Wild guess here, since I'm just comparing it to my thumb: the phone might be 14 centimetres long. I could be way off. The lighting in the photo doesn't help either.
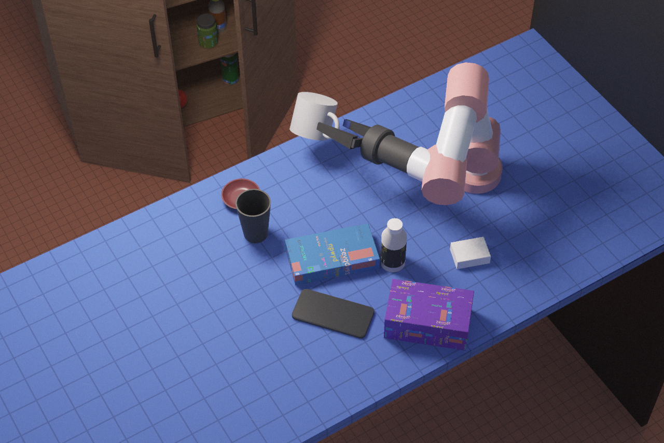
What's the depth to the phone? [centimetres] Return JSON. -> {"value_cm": 251}
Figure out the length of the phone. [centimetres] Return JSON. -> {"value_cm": 15}
